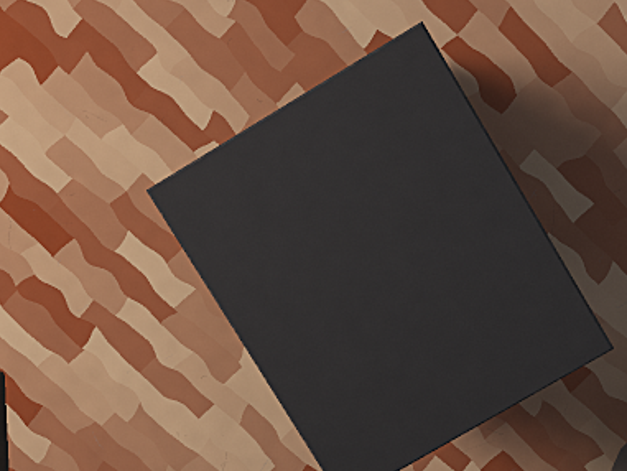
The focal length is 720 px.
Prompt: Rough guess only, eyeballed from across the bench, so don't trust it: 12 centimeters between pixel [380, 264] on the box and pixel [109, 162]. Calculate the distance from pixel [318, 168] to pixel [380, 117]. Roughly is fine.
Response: Roughly 2 centimeters in a straight line.

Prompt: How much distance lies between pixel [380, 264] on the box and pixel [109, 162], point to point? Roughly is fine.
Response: approx 15 centimeters

